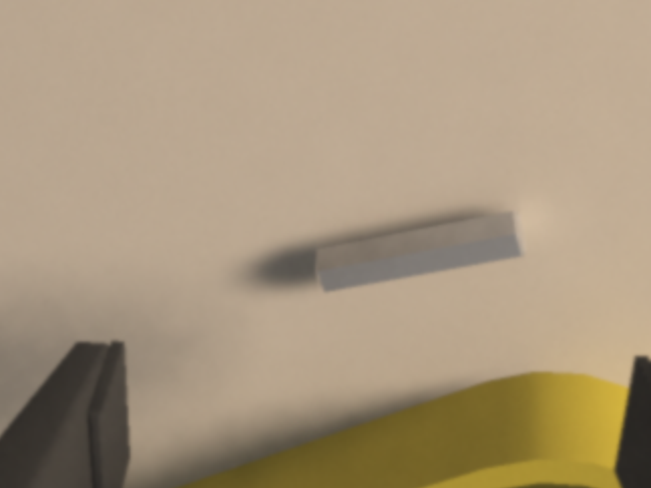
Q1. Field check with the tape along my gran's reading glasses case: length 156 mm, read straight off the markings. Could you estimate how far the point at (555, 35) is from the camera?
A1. 154 mm

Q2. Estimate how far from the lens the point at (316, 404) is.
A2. 195 mm

